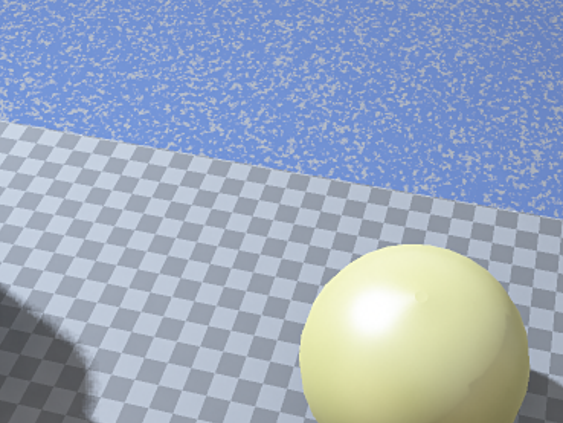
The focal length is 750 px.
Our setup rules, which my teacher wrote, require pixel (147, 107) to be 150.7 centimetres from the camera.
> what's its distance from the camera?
The z-distance from the camera to pixel (147, 107) is 149.8 centimetres.
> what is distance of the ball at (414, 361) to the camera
The camera is separated from the ball at (414, 361) by 18.2 centimetres.
